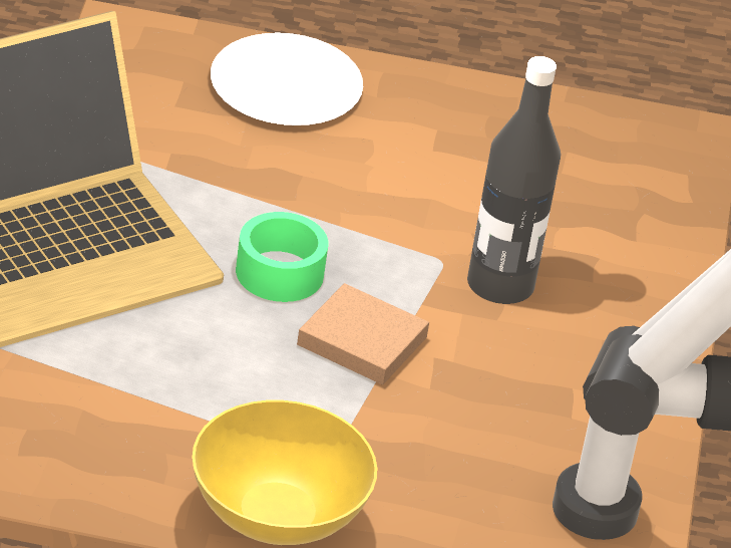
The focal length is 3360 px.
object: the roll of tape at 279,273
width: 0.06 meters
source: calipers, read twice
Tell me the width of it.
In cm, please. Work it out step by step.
True size = 6.0 cm (from the question)
Answer: 6.0 cm
